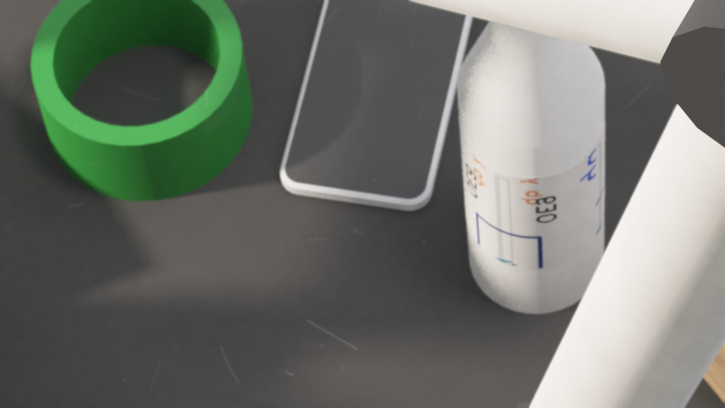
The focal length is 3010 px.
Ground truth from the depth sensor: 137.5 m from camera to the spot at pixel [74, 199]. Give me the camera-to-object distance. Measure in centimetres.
Roughly 137.5 cm. The 137.5 m figure must have the wrong number or unit.
